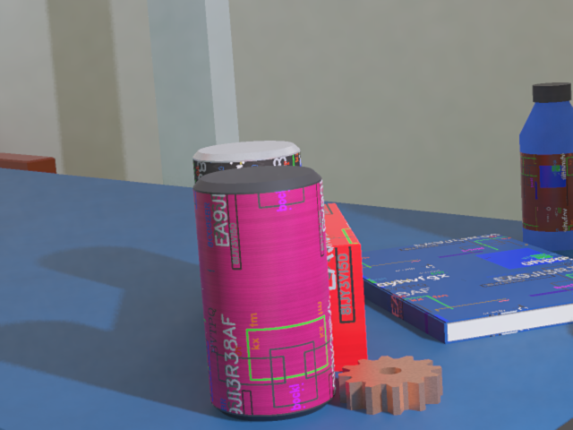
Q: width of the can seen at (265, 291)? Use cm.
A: 6.4
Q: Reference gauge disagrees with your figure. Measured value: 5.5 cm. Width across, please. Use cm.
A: 5.5
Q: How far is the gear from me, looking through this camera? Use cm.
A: 52.7
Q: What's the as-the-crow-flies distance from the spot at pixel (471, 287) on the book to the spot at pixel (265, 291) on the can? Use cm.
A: 20.8
